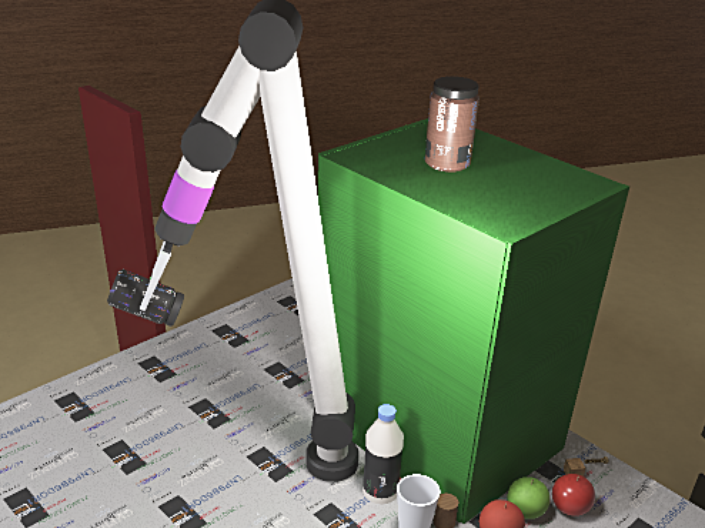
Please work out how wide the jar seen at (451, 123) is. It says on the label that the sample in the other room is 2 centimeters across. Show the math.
Depth ≈ 127.5 cm
Endpoints: (429, 121), (474, 126)
Size in pixels = √((474 - 429)² + (126 - 121)²) = 45 px
Focal length ≈ 820 px
Actual size = depth × size in pixels / focal length = 127.5 × 45 / 820 = 7.0 cm
